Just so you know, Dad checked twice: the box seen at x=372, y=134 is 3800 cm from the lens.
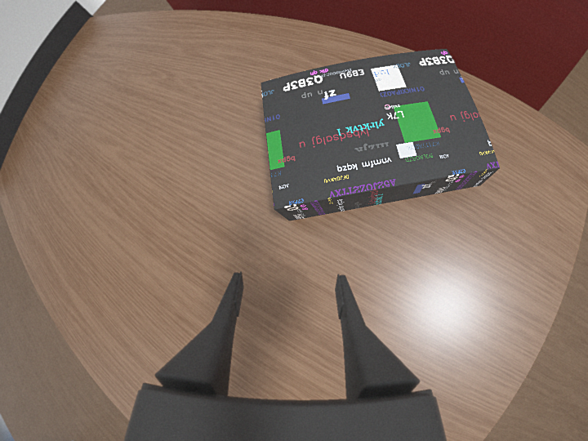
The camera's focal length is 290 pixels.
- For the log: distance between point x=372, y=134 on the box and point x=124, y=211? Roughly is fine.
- 41 cm
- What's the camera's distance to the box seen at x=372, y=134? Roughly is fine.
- 3800 cm can't be right. It looks like about 29 cm.
